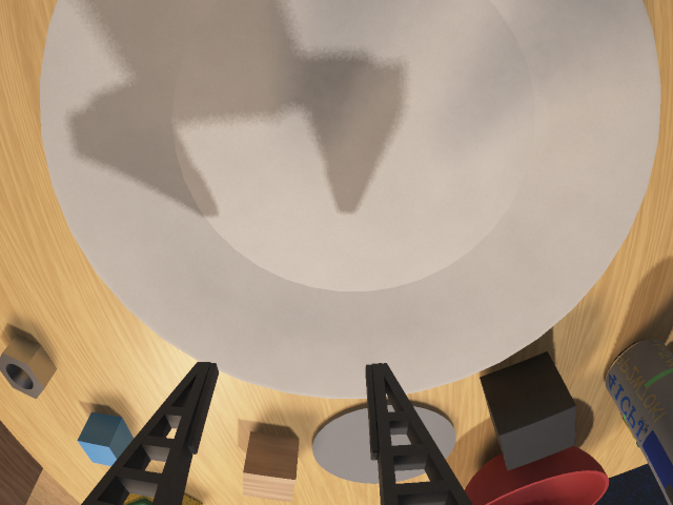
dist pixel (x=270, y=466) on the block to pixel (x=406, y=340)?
12.7 cm
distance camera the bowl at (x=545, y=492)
28.6 cm
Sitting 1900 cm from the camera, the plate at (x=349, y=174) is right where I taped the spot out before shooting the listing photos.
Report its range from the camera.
1900 cm can't be right. It looks like about 16.9 cm.
